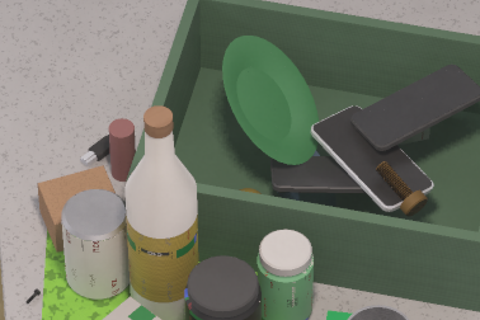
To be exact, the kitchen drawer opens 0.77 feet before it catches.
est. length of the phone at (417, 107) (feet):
0.5
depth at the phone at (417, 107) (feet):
10.2
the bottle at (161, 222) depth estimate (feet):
9.6
